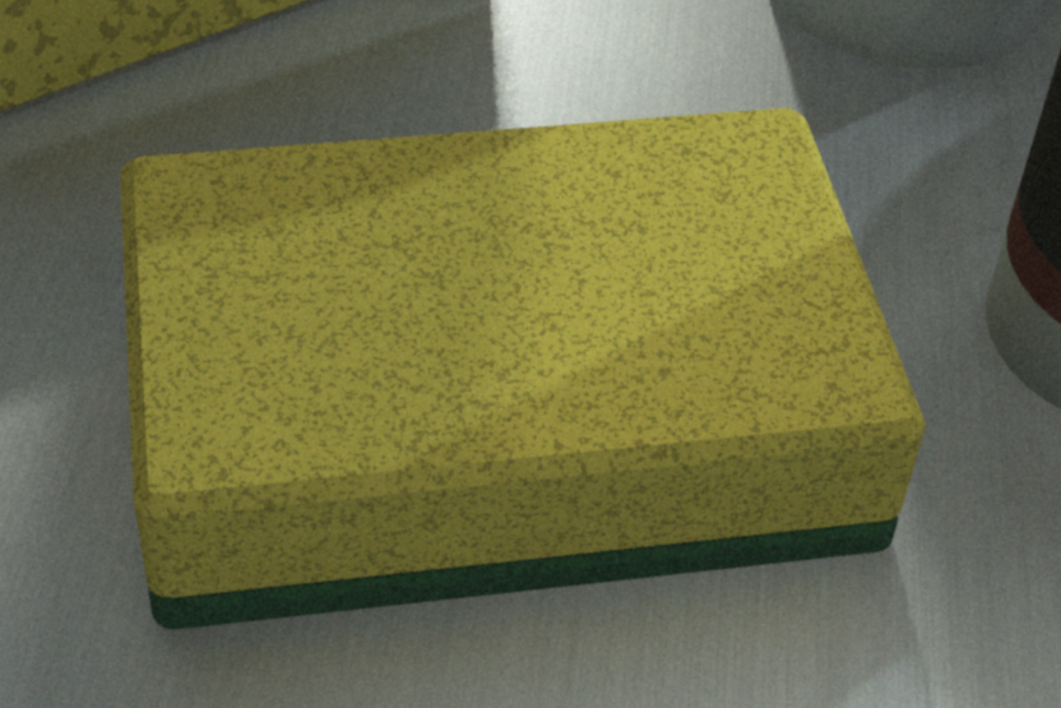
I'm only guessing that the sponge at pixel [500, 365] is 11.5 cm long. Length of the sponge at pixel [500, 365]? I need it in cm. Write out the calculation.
Depth ≈ 25.7 cm
Edge pixels: (129, 396), (881, 313)
Span in pixels = √((881 - 129)² + (396 - 313)²) = 757 px
Focal length ≈ 1990 px
Real span = depth · span in pixels / focal length = 25.7 · 757 / 1990 = 9.8 cm
